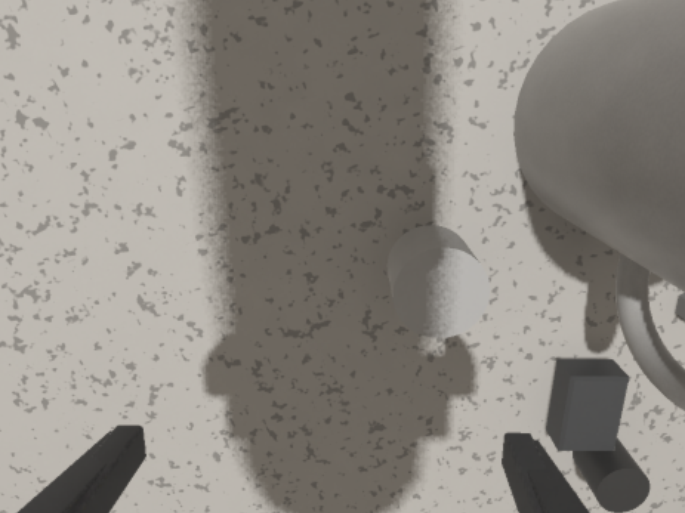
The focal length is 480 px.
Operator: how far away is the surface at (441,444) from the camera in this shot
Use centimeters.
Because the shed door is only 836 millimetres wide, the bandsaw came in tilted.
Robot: 20.8
